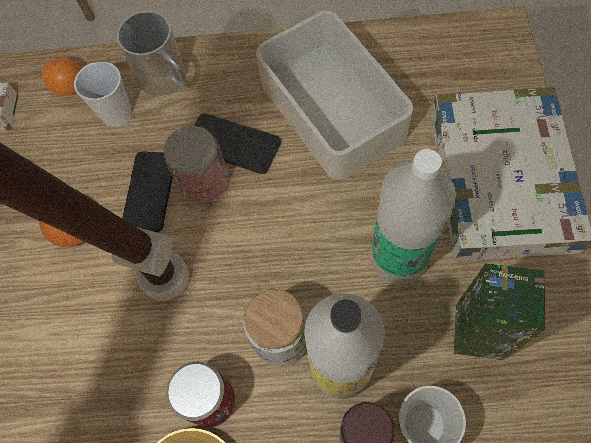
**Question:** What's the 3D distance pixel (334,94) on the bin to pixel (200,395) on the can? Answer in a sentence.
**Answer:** Measured in 3D, the distance from pixel (334,94) on the bin to pixel (200,395) on the can is 562 mm.

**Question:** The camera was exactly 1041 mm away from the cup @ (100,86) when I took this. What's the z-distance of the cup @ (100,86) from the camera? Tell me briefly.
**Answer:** The camera is separated from the cup @ (100,86) by 1041 mm.

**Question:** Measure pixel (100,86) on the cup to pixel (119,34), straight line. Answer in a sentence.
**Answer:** The segment joining pixel (100,86) on the cup and pixel (119,34) has a length of 95 mm.

